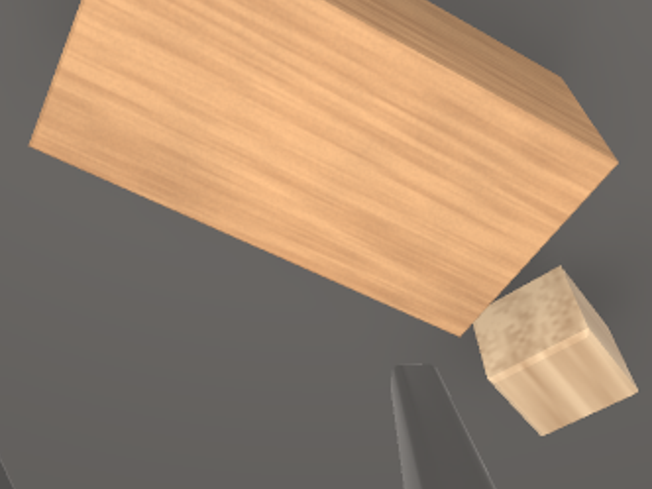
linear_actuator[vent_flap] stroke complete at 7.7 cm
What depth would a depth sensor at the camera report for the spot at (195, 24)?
14.4 cm
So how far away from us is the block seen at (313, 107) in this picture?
15.4 cm
